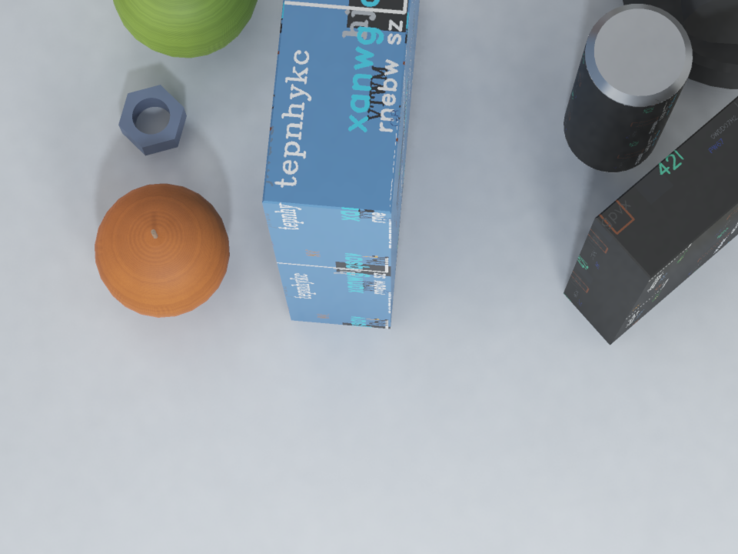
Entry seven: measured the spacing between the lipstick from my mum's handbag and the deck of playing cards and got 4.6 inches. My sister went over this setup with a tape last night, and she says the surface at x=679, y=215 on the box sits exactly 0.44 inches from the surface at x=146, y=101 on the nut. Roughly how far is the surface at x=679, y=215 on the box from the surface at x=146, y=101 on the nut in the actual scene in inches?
I think there's been a mix-up: it looks like 13 inches, not 0.44 inches.
